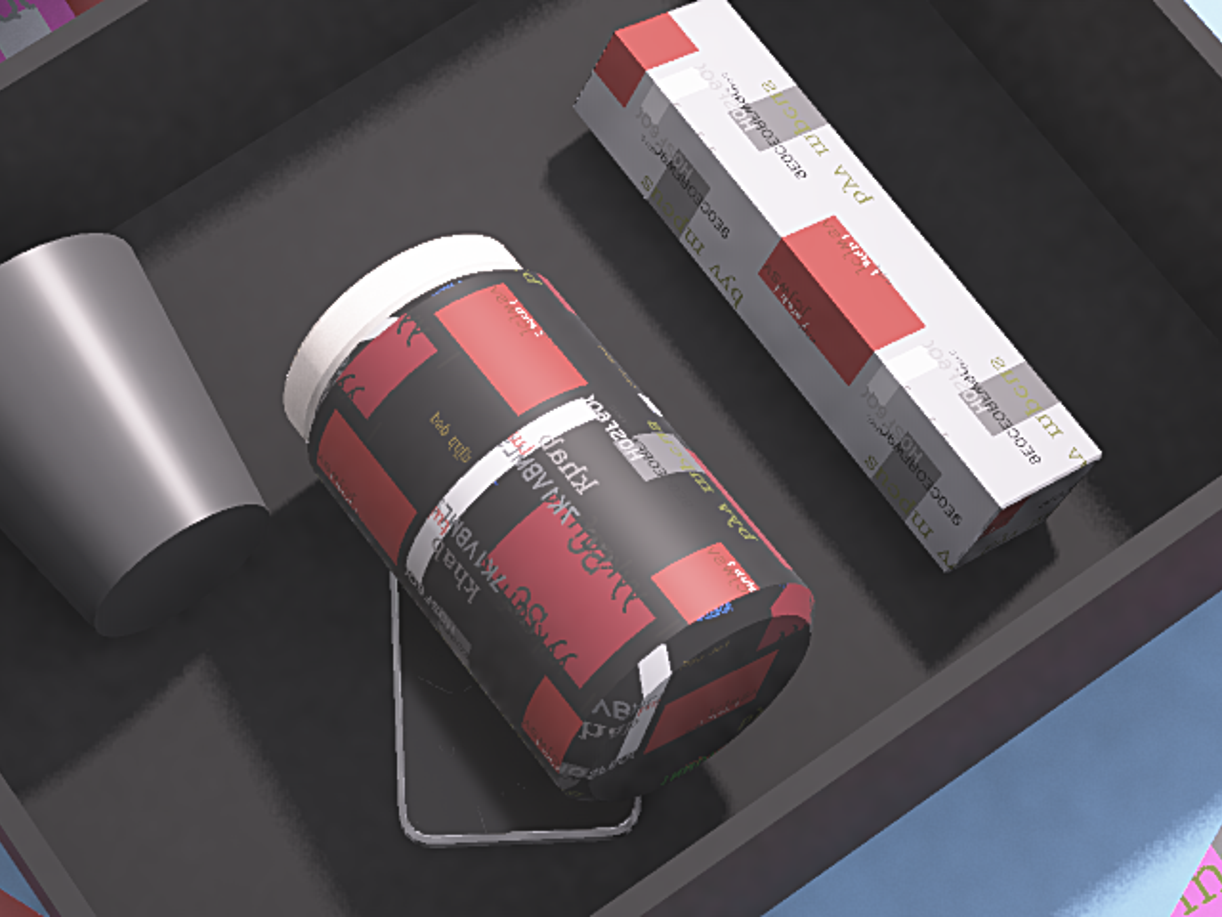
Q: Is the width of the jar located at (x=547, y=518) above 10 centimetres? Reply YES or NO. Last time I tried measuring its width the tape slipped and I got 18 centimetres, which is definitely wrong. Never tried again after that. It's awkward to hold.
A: NO.
